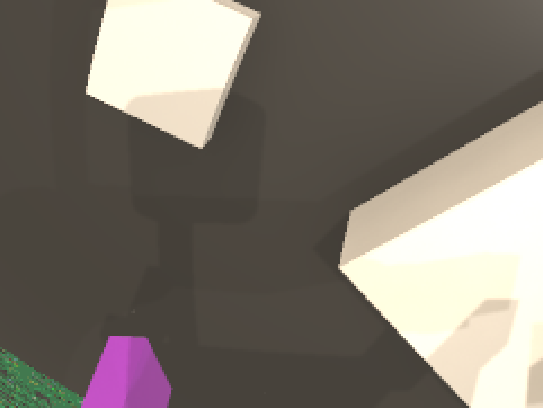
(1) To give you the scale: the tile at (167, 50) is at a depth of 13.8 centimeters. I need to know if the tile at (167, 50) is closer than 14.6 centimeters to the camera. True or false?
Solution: true
